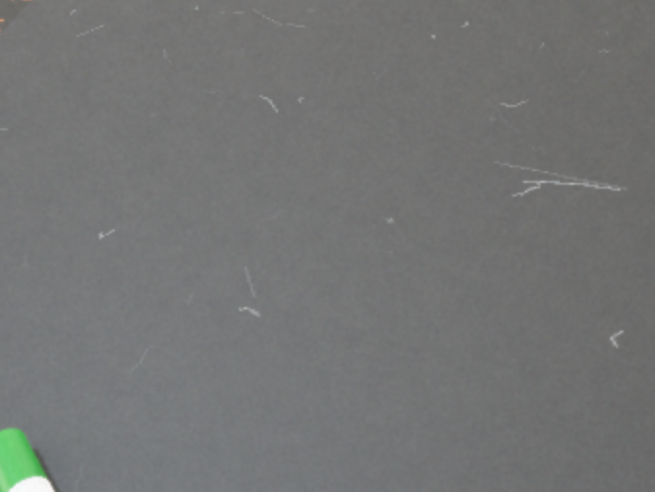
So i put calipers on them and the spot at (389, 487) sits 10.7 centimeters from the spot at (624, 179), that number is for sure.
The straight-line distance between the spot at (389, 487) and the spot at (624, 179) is 10.7 centimeters.
